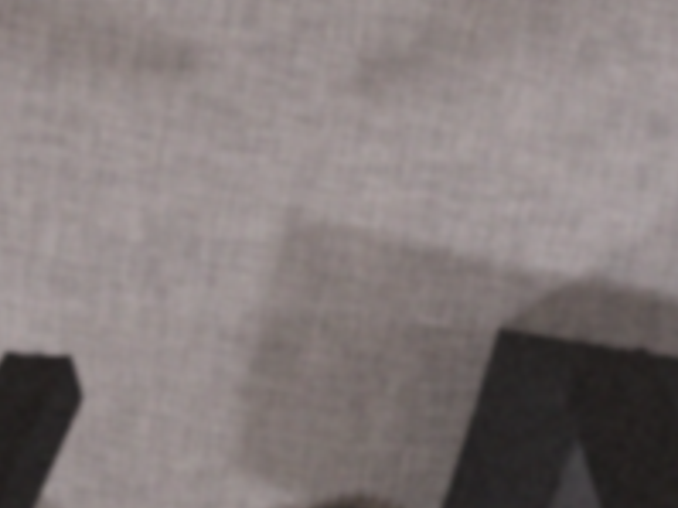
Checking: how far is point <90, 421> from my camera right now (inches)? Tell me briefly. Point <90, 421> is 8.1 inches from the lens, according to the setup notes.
The depth is 8.1 inches.
